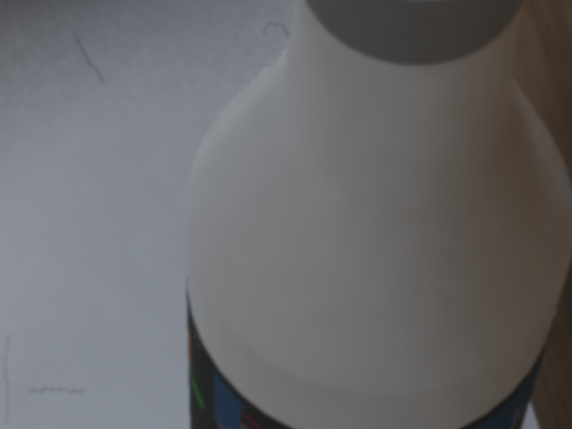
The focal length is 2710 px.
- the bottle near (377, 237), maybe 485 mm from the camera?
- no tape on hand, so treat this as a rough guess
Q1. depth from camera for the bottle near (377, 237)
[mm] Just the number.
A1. 380

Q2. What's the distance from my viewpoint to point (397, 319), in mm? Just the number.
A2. 392

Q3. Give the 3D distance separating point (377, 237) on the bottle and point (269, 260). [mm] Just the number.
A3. 21

